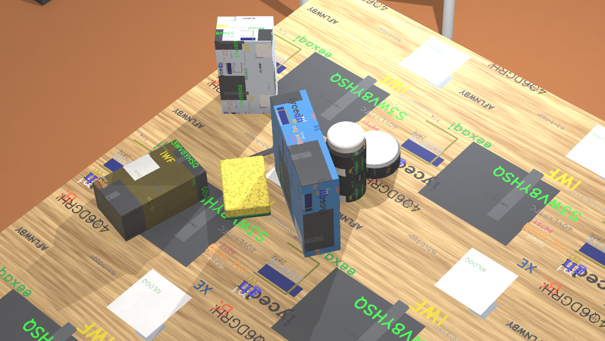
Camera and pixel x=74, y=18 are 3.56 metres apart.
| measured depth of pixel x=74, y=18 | 3.56 metres |
